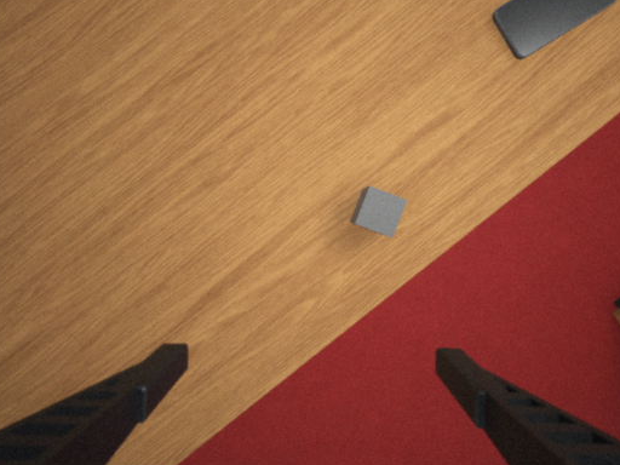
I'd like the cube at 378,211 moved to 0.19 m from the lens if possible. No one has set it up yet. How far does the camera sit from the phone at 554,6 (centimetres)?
That's 33.6 centimetres.

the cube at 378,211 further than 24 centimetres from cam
yes

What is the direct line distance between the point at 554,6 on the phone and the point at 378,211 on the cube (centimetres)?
They're about 34.3 centimetres apart.

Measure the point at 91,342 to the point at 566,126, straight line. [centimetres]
That's roughly 66 centimetres.

